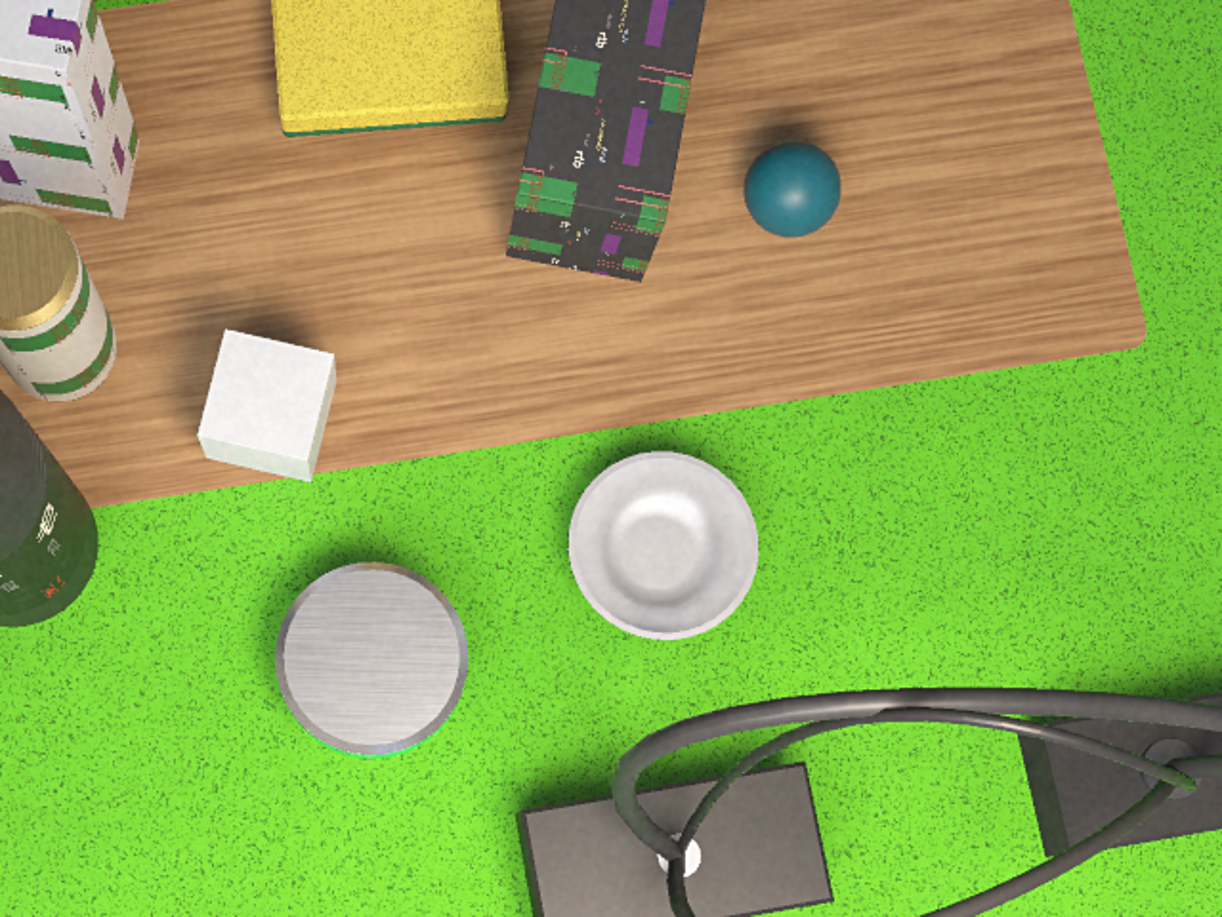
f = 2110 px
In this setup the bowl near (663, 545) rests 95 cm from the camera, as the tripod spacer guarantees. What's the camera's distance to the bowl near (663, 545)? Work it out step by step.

Depth: about 95.0 cm (from the question)
Answer: 95.0 cm
